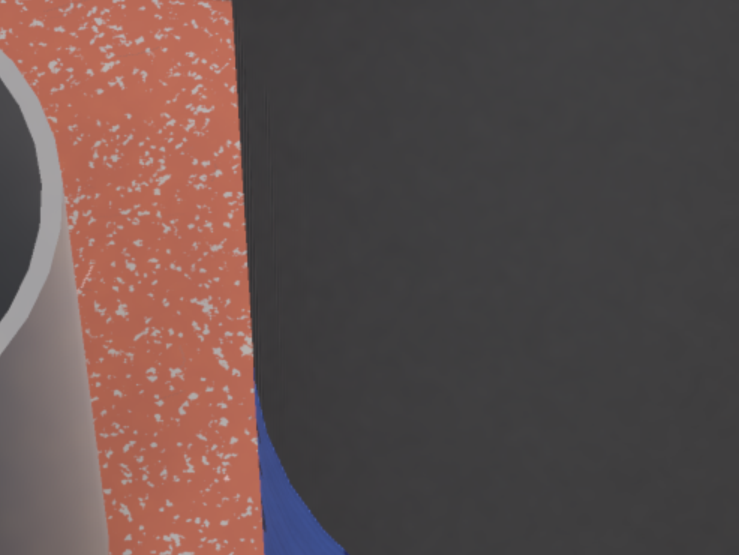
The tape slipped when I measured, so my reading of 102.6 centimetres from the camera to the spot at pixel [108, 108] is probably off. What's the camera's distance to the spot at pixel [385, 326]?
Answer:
~38.4 centimetres.
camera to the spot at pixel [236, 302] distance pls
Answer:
~63.9 centimetres.
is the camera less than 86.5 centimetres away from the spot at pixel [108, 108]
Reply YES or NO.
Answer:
YES.
